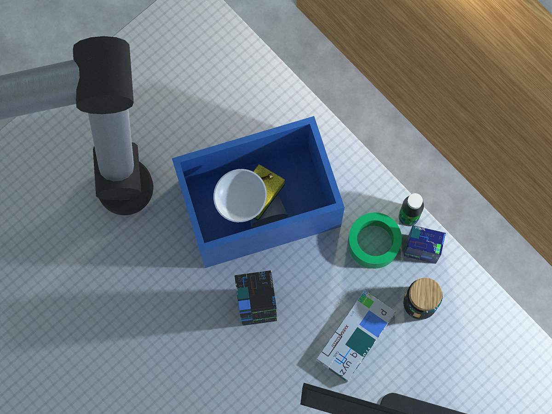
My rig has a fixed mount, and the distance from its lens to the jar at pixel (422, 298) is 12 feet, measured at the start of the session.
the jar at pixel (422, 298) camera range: 12 feet
